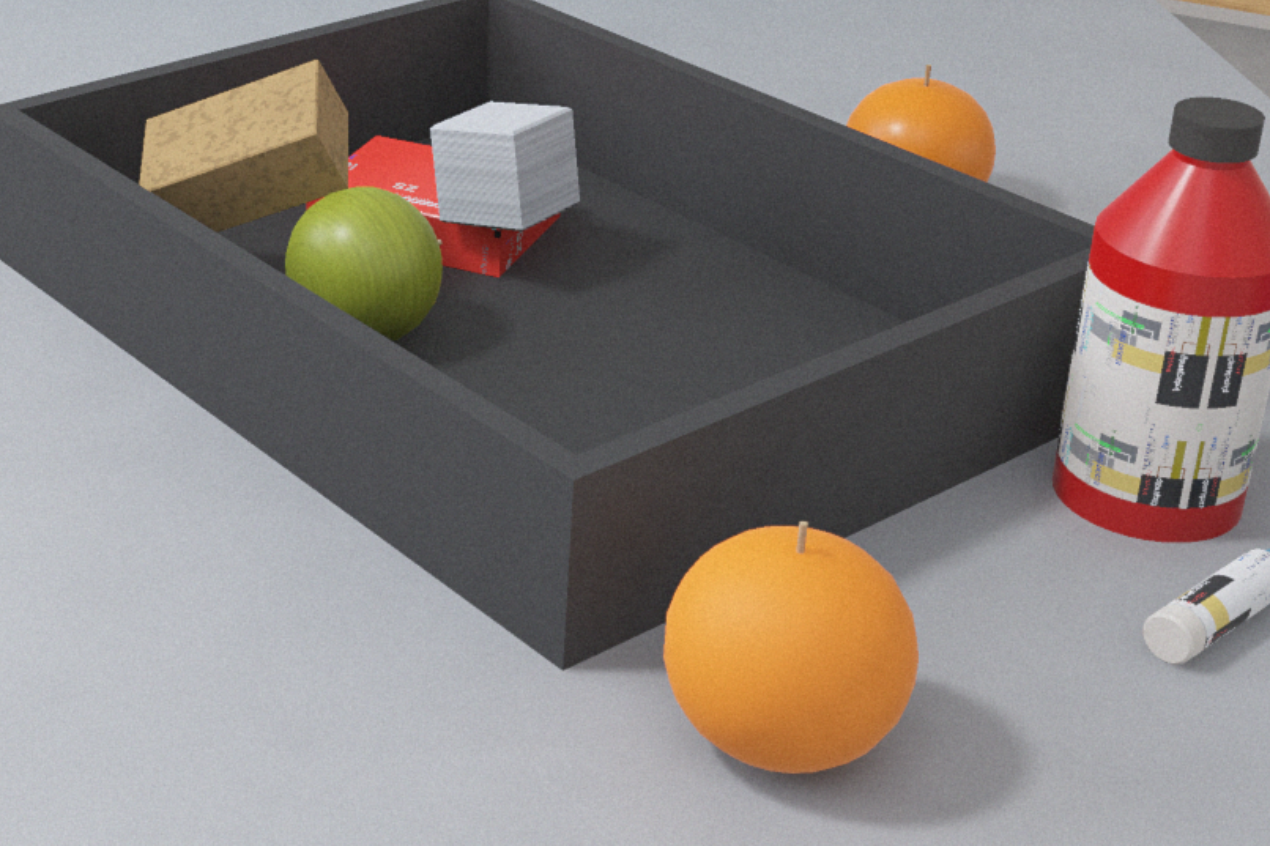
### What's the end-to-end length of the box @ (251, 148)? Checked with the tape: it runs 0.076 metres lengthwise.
0.076 metres

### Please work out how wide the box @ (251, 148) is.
0.048 metres

